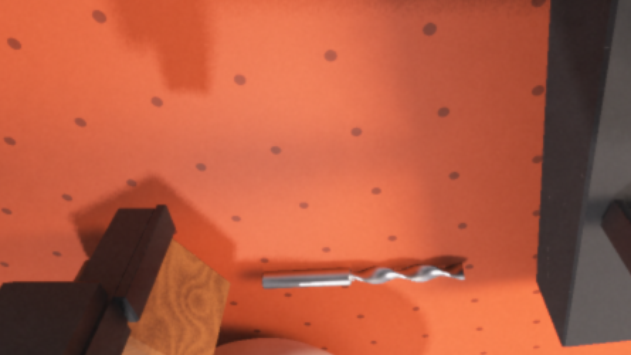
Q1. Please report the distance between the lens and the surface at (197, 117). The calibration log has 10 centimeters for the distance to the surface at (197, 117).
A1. 10 centimeters

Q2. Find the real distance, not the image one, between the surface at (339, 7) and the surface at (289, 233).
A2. about 7 centimeters

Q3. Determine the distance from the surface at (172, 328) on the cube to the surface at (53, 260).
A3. about 5.4 centimeters

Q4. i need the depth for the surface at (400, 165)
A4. about 10.7 centimeters

